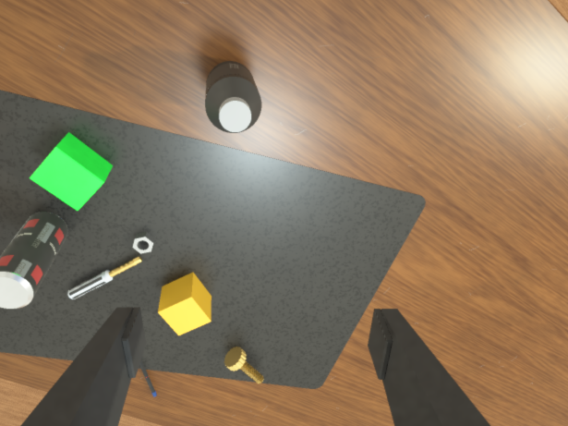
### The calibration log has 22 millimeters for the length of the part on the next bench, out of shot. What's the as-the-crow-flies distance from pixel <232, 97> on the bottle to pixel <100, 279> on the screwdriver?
About 354 millimeters.

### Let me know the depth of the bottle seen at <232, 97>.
About 379 millimeters.

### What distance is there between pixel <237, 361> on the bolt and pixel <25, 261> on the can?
About 373 millimeters.

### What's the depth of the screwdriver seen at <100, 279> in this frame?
About 568 millimeters.

